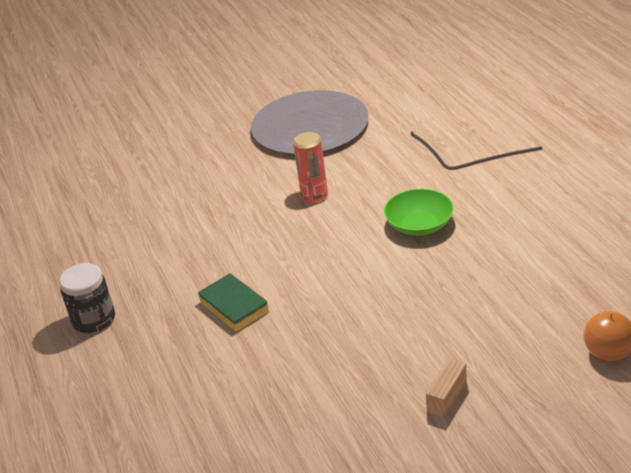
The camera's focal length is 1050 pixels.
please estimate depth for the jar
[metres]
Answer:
1.76 m.
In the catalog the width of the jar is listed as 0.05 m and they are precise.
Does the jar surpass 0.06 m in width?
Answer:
No.
